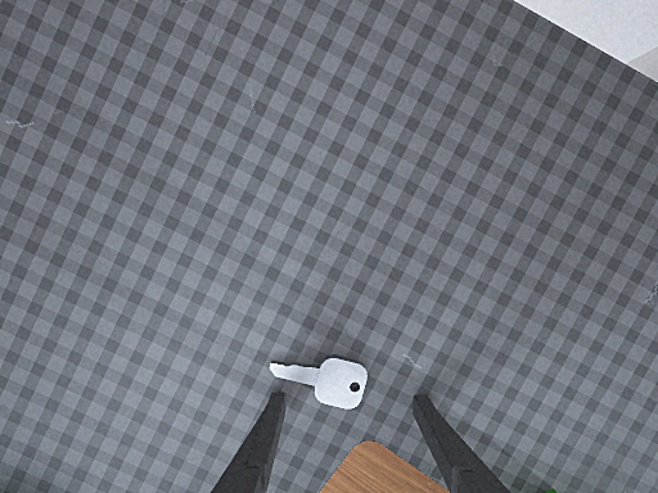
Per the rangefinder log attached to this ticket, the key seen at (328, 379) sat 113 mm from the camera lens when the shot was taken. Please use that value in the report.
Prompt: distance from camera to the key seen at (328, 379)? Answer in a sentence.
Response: The stated value is 113 mm.

